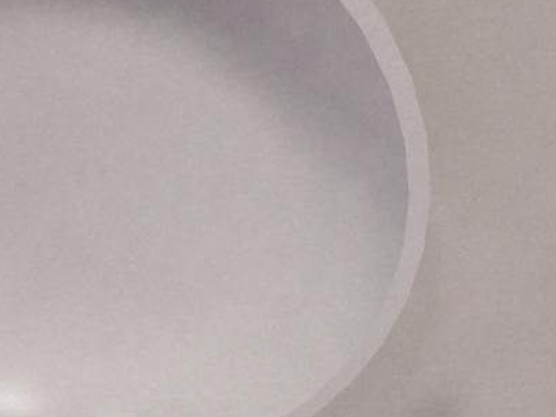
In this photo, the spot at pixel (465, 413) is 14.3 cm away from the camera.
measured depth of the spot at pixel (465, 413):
14.3 cm
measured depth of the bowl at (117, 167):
11.3 cm
